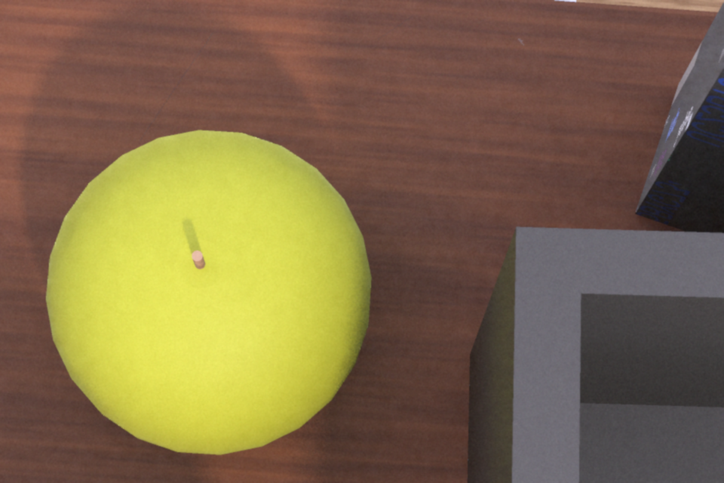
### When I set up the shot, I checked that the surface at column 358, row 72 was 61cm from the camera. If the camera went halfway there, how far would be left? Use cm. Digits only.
30.5

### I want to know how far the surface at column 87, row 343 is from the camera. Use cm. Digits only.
53.2

